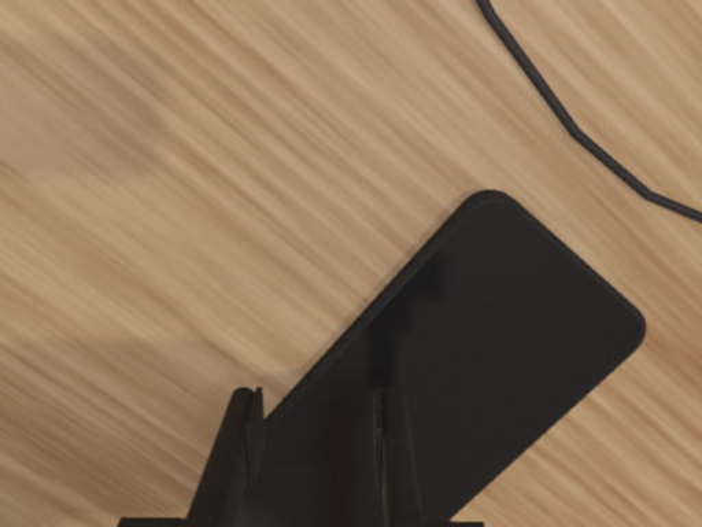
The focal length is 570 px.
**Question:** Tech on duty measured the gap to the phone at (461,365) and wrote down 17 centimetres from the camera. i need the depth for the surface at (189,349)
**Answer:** 18 centimetres.

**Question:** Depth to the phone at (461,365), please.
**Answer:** 17 centimetres.

